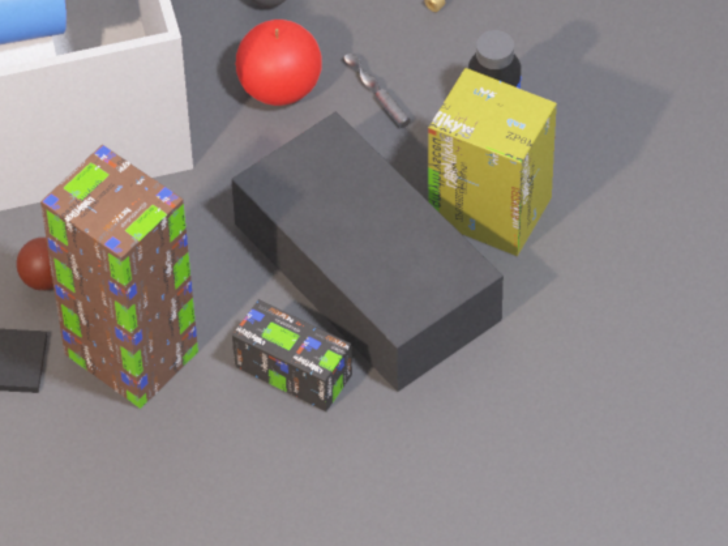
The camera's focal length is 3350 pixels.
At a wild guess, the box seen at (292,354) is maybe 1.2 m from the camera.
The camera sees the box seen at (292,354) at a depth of 2.58 m.
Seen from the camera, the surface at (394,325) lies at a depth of 2.57 m.
